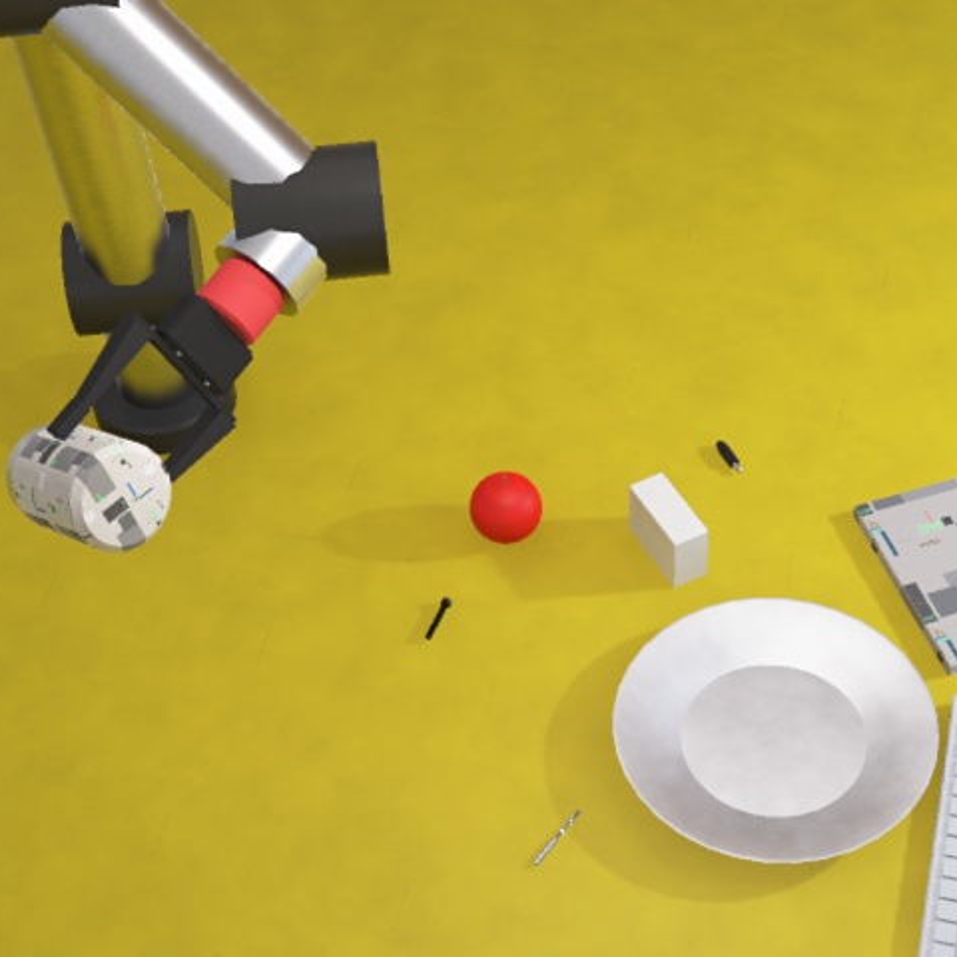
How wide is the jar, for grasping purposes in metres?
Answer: 0.08 m.
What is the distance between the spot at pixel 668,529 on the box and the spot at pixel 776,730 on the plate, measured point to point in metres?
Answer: 0.2 m.
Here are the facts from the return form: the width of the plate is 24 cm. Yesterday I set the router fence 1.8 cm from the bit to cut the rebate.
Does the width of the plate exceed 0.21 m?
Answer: Yes.
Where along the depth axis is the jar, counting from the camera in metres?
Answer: 1.29 m.
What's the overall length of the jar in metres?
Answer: 0.11 m.
